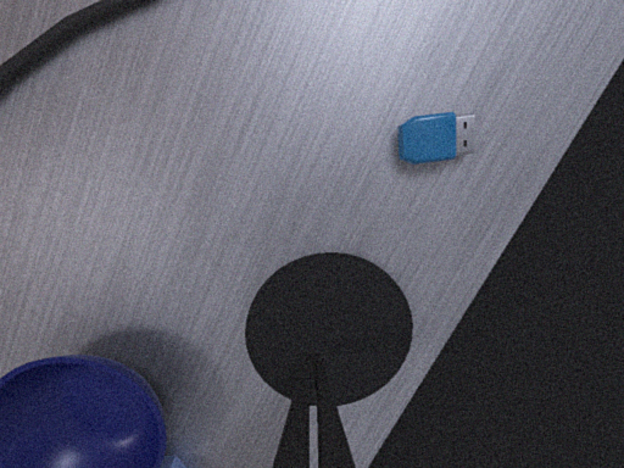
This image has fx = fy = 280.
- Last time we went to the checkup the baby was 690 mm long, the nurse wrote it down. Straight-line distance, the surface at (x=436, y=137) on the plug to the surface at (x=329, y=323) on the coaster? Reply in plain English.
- Measured in 3D, the distance from the surface at (x=436, y=137) on the plug to the surface at (x=329, y=323) on the coaster is 109 mm.
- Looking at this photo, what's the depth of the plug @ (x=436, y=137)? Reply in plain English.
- The plug @ (x=436, y=137) sits 130 mm from the camera.
